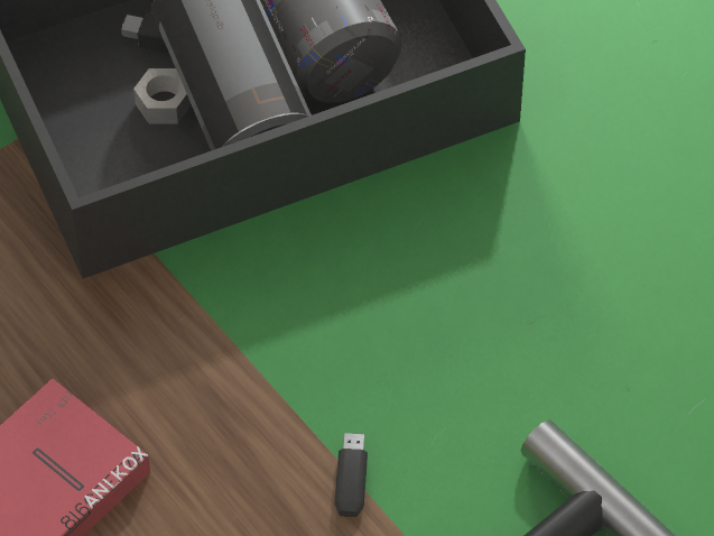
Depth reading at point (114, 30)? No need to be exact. 182 centimetres
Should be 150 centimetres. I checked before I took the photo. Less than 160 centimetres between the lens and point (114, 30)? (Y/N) Y
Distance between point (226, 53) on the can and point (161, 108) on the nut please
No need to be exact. 6 centimetres
